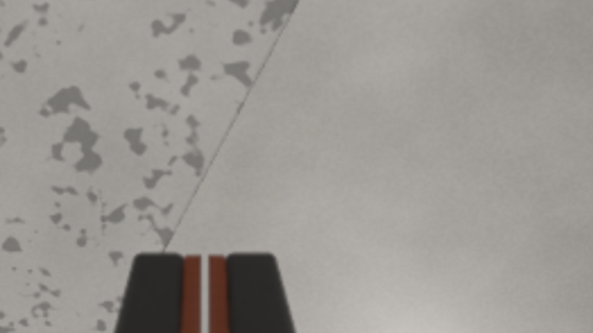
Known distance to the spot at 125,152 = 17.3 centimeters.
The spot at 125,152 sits 17.3 centimeters from the camera.
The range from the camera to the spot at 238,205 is 18.1 centimeters.
